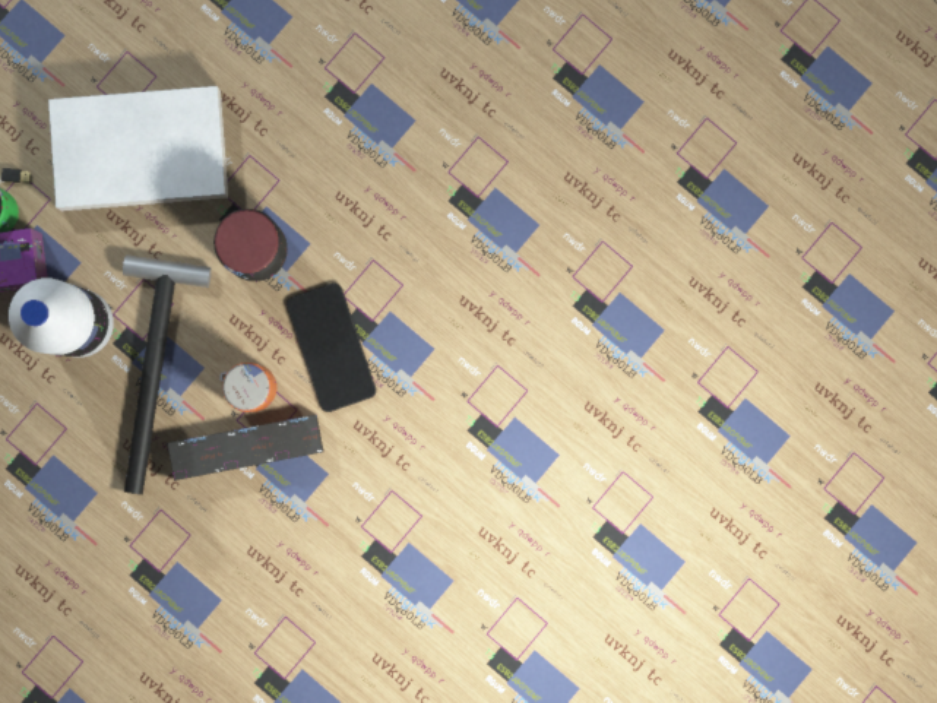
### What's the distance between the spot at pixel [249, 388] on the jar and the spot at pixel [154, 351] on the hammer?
Looks like 16 cm.

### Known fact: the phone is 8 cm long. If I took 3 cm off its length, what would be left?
That would be 5 cm.

